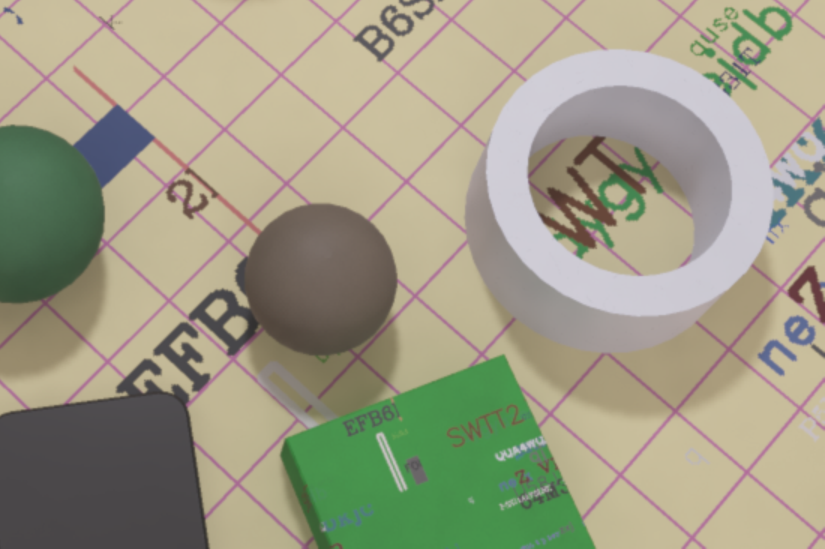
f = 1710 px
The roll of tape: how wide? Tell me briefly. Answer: The roll of tape: about 11.5 centimeters.
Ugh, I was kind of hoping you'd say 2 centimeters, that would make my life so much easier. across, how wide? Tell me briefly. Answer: 11.5 centimeters, roughly.
